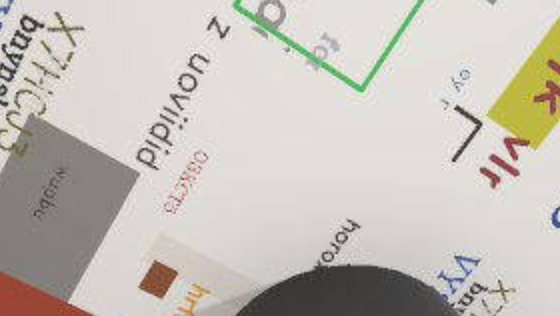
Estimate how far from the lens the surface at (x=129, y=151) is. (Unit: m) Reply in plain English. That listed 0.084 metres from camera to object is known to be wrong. Around 0.173 metres.
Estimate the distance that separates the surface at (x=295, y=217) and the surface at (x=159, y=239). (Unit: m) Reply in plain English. It comes to 0.049 metres.
